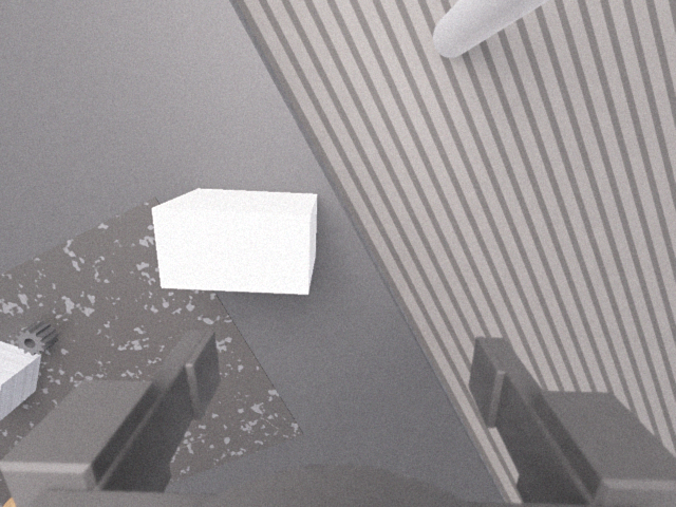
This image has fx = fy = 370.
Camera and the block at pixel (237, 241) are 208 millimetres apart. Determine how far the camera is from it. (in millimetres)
208 millimetres.
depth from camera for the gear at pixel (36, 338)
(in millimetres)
294 millimetres.
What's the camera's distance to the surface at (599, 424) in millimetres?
72 millimetres.
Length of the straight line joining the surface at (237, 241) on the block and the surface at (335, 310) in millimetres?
122 millimetres.
